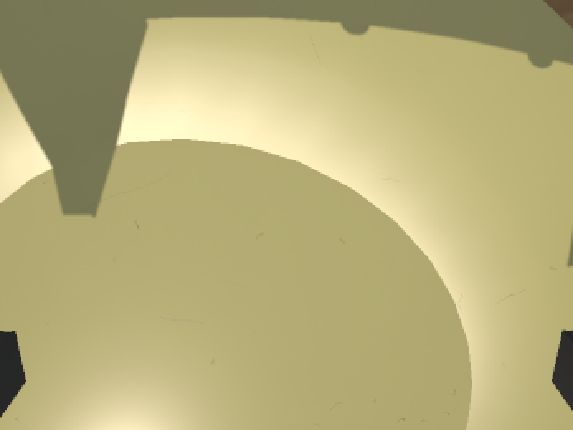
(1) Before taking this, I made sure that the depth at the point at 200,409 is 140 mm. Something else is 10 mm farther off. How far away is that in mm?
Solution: 150 mm
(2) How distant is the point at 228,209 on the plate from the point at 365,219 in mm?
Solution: Around 29 mm
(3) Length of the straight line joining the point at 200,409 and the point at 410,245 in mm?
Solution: Around 65 mm
